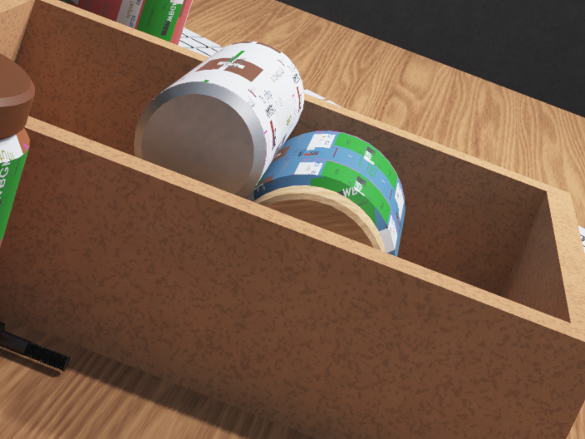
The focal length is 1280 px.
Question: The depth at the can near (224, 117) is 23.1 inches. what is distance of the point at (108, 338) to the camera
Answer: 22.7 inches

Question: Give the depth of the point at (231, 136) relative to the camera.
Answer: 23.2 inches

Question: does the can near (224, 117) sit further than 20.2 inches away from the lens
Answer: yes

